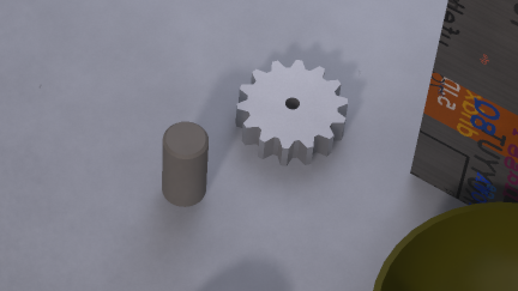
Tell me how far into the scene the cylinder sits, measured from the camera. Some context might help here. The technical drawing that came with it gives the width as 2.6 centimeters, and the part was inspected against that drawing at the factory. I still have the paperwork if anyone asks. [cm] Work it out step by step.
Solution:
True size ~ 2.6 cm (given)
Opposite edges: (162, 164), (206, 164)
Size in pixels = 206 - 162 = 44 px
Focal length ~ 1840 px
Depth = focal length * true size / size in pixels = 1840 * 2.6 / 44 = 108.7 cm
